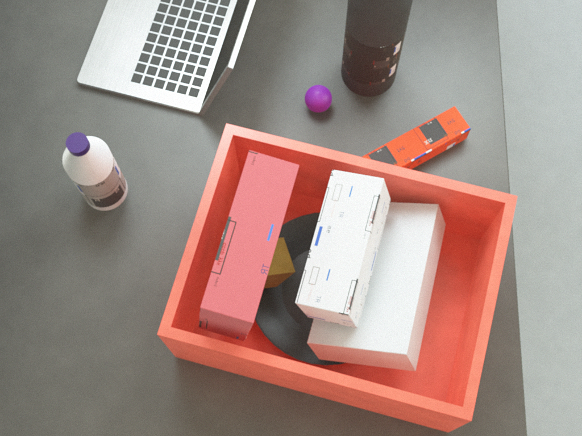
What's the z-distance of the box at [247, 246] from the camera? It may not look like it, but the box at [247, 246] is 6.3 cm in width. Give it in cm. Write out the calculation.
Actual size = 6.3 cm (your figure)
Edge pixels: (221, 238), (272, 253)
Size in pixels = √((272 − 221)² + (253 − 238)²) = 53 px
Focal length ≈ 860 px
Distance = focal length × actual size ÷ size in pixels = 860 × 6.3 ÷ 53 = 102.2 cm
